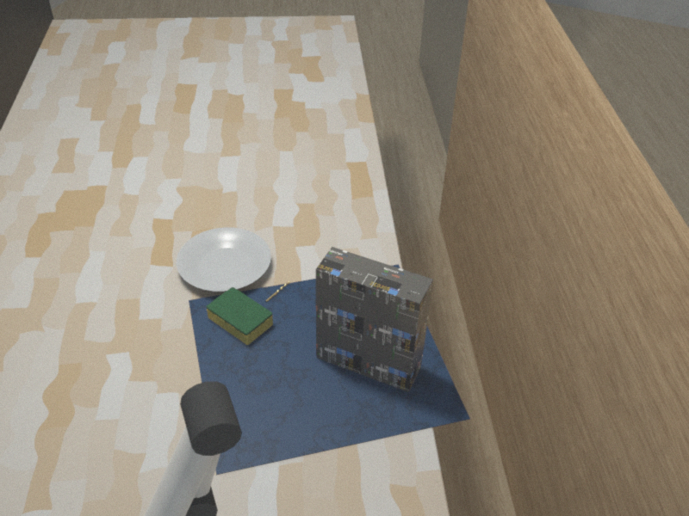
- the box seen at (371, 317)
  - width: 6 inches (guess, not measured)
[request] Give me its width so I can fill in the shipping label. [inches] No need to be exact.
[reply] Width-wise, the box seen at (371, 317) comes in at 7 inches.
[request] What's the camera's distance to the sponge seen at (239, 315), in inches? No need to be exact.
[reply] The depth of the sponge seen at (239, 315) is 52 inches.
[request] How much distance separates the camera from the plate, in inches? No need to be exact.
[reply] The plate is at a depth of 58 inches.
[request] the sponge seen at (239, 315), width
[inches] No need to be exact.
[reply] Width-wise, the sponge seen at (239, 315) comes in at 3 inches.
